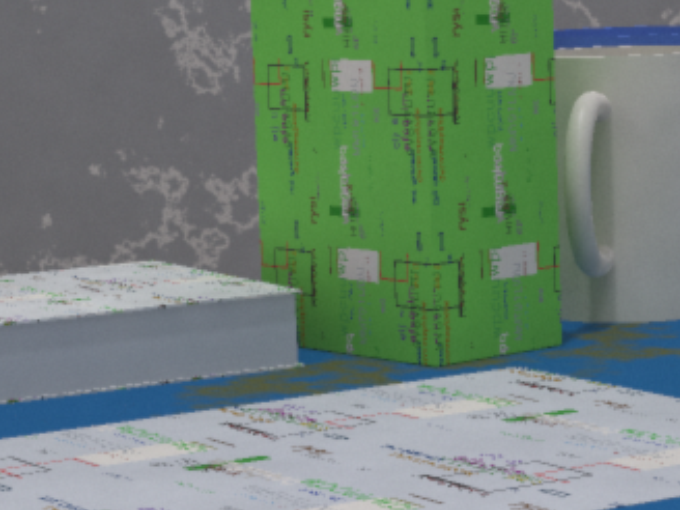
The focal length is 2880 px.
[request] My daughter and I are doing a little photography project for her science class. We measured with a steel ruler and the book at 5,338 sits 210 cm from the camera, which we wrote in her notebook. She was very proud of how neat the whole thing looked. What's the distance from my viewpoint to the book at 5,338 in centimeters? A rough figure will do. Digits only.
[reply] 210
